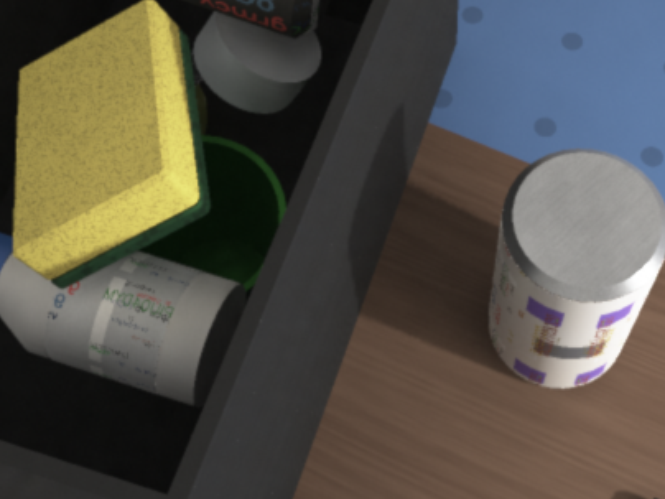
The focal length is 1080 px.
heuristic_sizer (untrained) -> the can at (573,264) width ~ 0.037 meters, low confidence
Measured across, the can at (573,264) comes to 0.062 meters.
